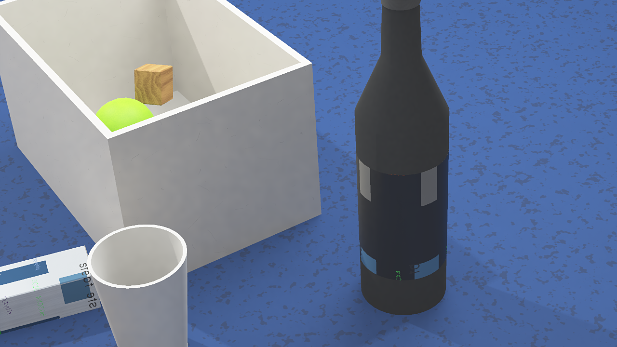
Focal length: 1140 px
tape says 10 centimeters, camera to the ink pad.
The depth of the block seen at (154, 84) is 113.4 centimeters.
